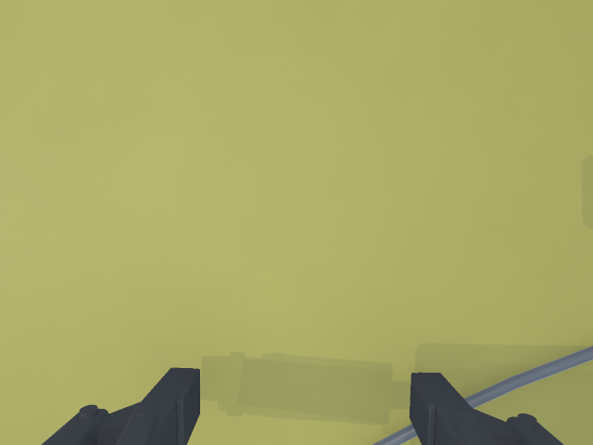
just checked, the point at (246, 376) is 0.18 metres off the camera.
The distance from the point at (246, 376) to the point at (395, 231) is 0.087 metres.
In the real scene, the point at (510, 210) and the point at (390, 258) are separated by 0.053 metres, point to point.
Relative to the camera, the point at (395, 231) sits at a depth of 0.177 metres.
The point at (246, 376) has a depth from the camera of 0.18 metres.
